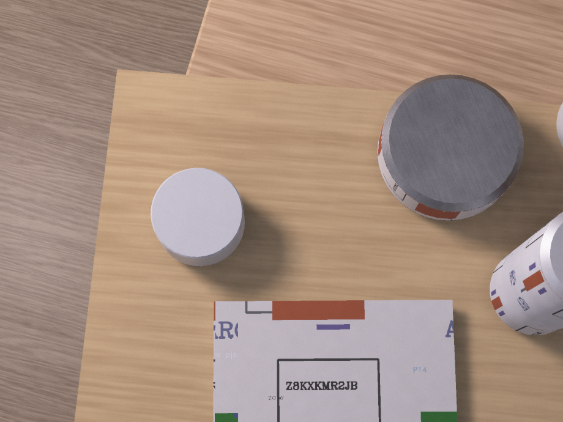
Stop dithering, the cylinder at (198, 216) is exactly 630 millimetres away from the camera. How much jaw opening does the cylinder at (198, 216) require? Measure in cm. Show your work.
Depth = 63.0 cm (given)
Endpoints: (157, 237), (240, 196)
Apparent size = sqrt((240 - 157)^2 + (237 - 196)^2) = 93 px
Focal length ≈ 1070 px
Physical size = depth * apparent size / focal length = 63.0 * 93 / 1070 = 5.5 cm
